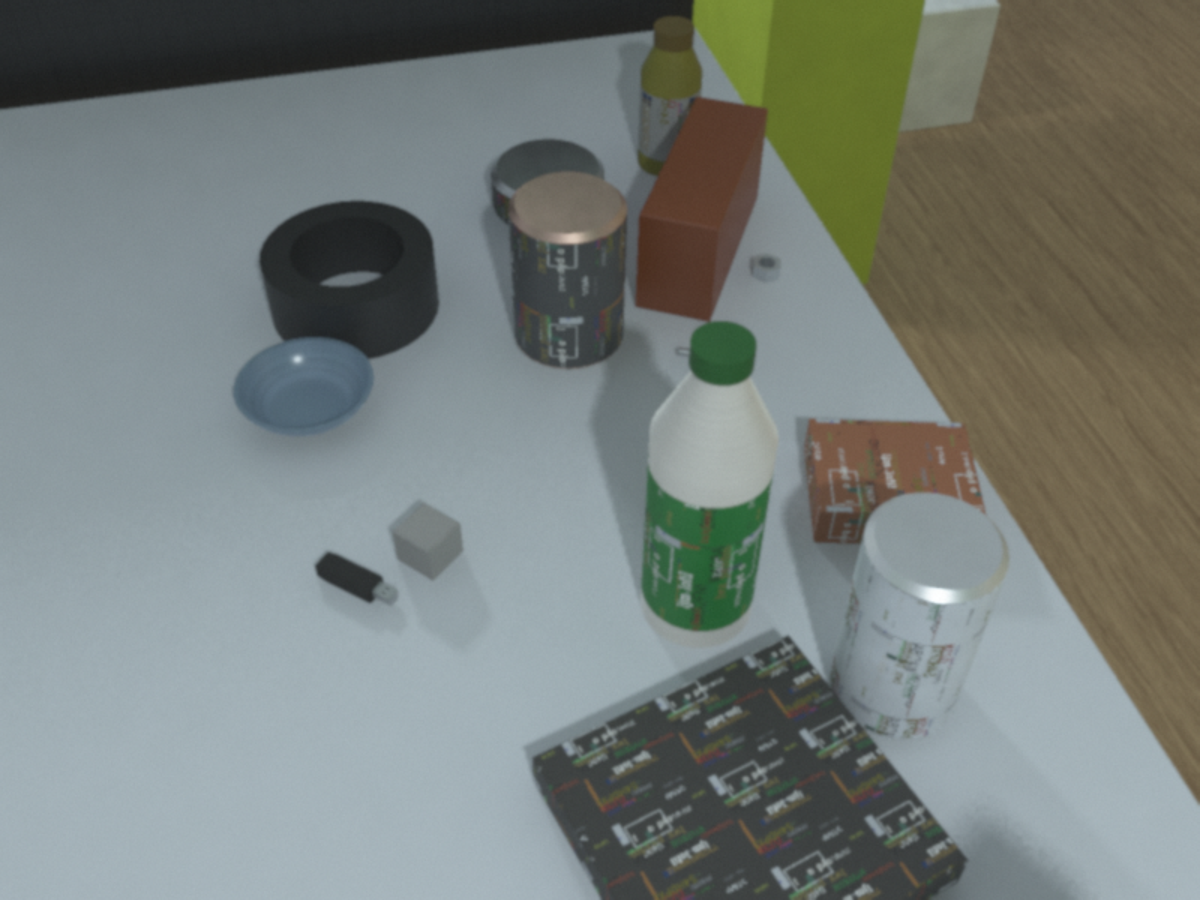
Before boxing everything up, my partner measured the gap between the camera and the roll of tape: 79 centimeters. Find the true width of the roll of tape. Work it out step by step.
Depth = 79.0 cm, as given
Edges: (265, 289), (435, 271)
Size in pixels = sqrt((435 - 265)^2 + (289 - 271)^2) = 171 px
Focal length: about 1260 px
Physical size = depth * size in pixels / focal length = 79.0 * 171 / 1260 = 10.7 cm
